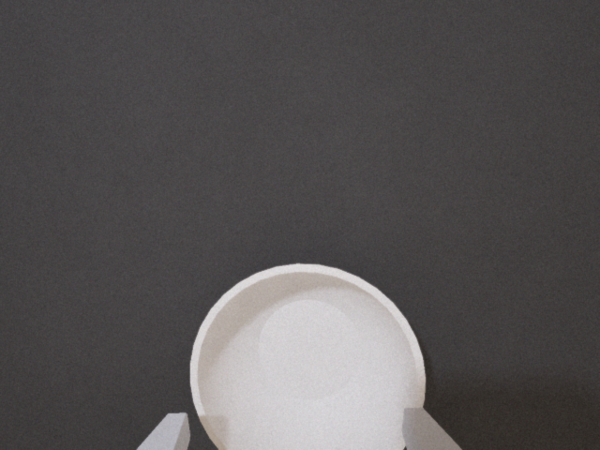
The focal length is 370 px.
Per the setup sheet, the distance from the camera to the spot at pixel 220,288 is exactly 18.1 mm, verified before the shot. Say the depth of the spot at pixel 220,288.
About 18.1 cm, going by the photo. Is 18.1 mm a typo?
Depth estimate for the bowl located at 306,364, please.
approx. 17.6 cm
